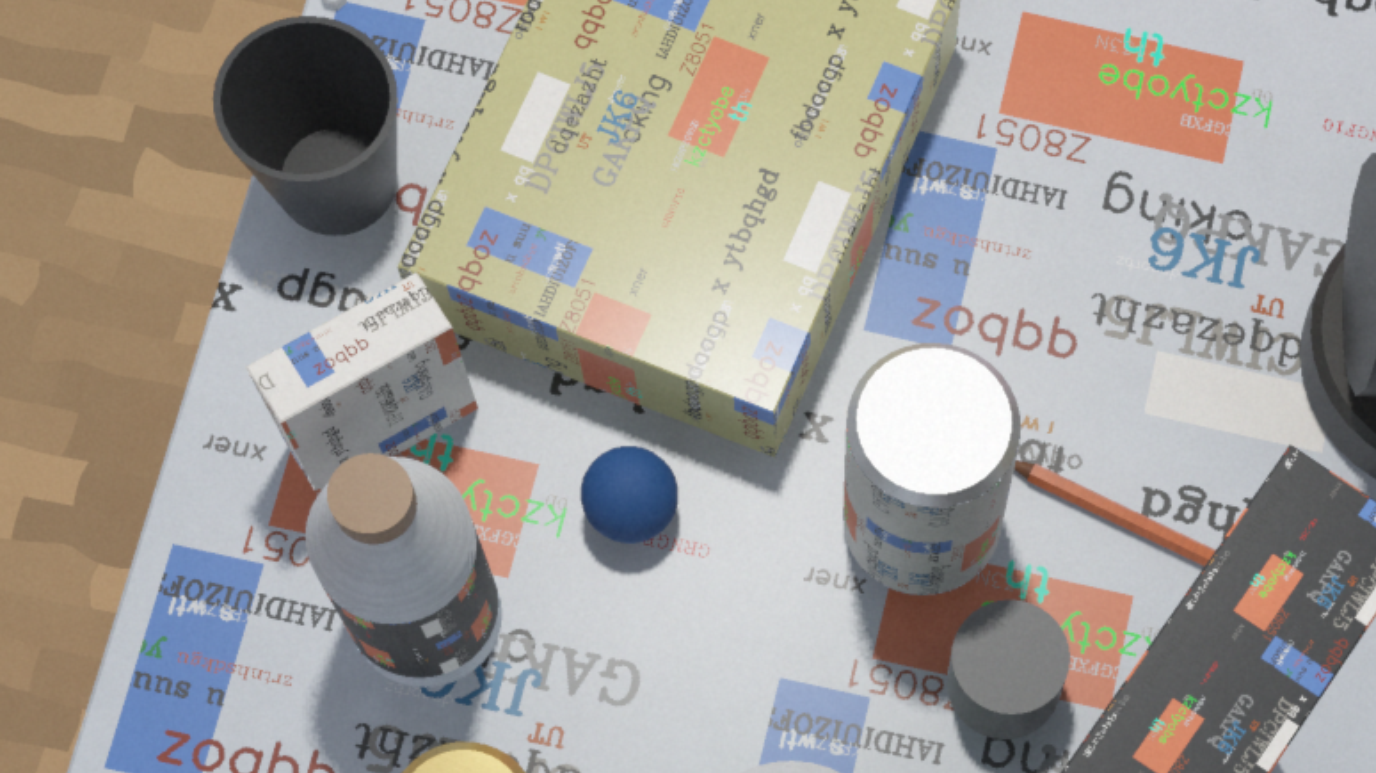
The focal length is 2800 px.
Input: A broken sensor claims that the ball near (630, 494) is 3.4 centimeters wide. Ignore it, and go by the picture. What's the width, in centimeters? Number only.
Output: 3.8
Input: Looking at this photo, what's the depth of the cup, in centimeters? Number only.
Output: 118.3
